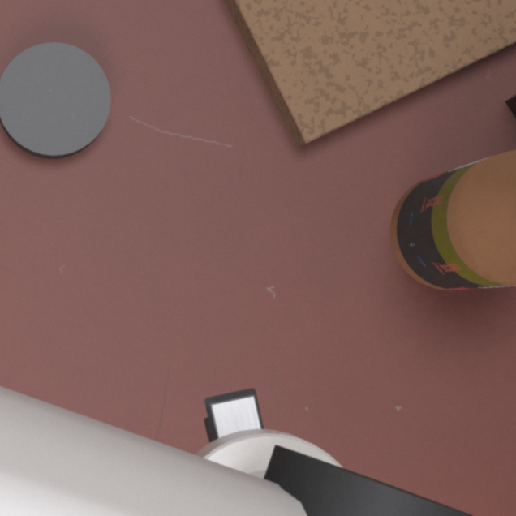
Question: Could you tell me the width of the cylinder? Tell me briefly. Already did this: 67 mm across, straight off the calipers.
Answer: From what you told me, 67 mm.

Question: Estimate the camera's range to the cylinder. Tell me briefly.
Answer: 1050 mm.

